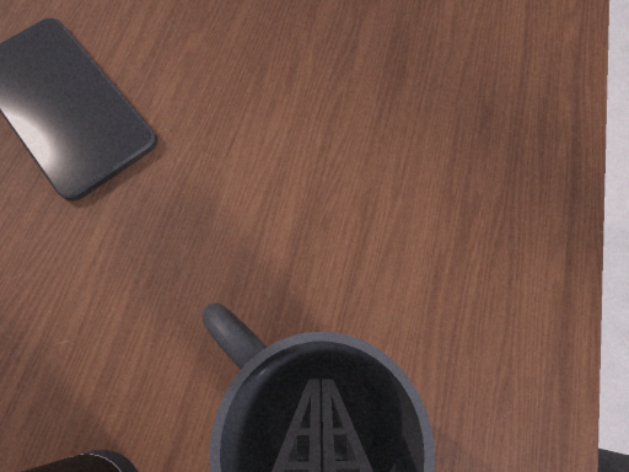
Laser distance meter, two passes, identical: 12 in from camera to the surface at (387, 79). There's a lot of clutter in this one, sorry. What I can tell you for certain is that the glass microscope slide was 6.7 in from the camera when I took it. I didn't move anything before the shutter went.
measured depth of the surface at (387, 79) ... 12 in
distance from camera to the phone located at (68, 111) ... 11.4 in
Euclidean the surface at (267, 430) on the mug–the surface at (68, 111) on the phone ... 10.1 in
